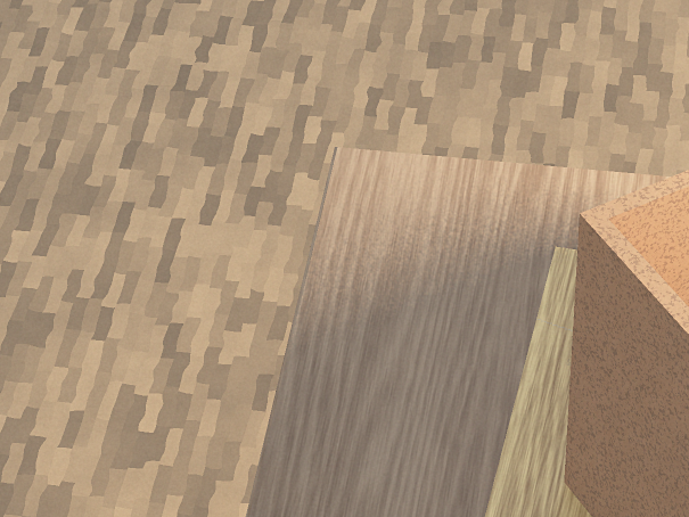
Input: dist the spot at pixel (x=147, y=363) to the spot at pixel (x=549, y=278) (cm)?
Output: 92.6
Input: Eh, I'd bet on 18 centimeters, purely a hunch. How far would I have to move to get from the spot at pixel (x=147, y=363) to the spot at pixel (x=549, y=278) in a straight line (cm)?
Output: 92.6
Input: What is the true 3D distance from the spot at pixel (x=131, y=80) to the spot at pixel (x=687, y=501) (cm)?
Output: 143.1
